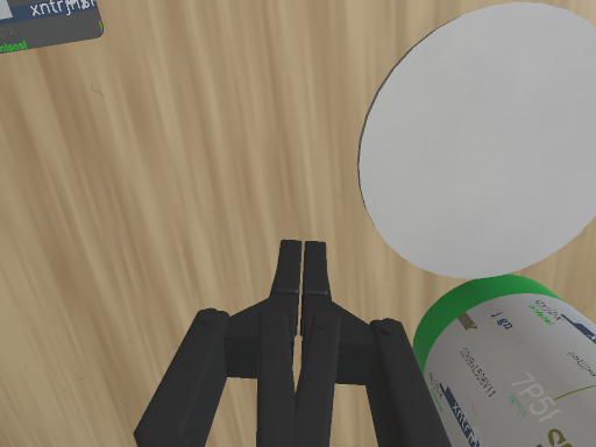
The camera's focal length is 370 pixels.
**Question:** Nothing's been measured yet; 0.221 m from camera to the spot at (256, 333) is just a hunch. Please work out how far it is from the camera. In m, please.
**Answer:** 0.086

